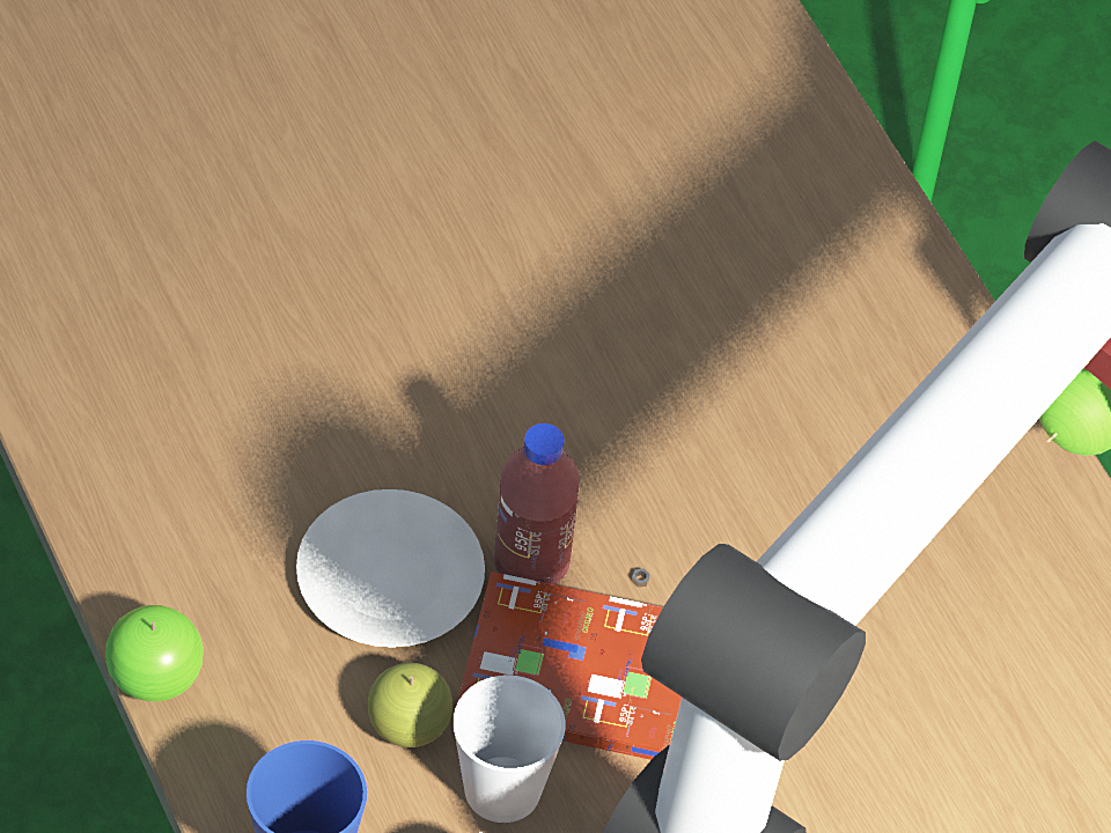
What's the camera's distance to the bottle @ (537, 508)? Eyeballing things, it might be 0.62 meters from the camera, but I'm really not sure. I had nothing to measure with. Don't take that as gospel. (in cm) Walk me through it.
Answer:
Physical size ≈ 6.0 cm
Endpoints: (498, 498), (575, 506)
Size in pixels = √((575 - 498)² + (506 - 498)²) = 77 px
Focal length ≈ 3850 px
Distance from the camera = focal length × physical size / size in pixels = 3850 × 6.0 / 77 = 300.0 cm
